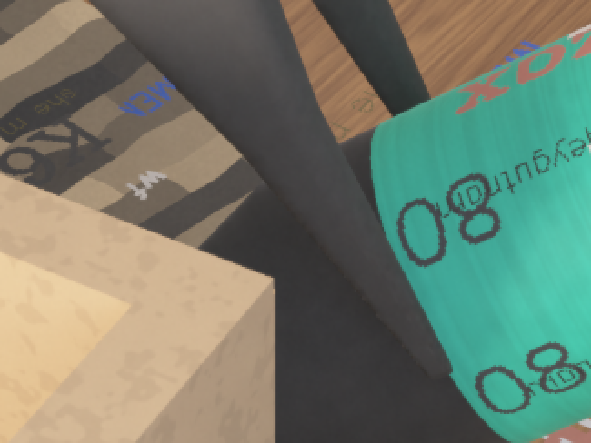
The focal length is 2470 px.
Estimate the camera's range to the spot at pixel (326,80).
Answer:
That's 60.4 centimeters.
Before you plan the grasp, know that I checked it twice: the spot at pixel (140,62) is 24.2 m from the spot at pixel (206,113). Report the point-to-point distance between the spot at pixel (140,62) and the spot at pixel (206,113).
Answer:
24.2 m can't be right. It looks like about 24.2 centimeters.
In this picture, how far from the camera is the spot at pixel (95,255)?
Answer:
29.7 centimeters, roughly.
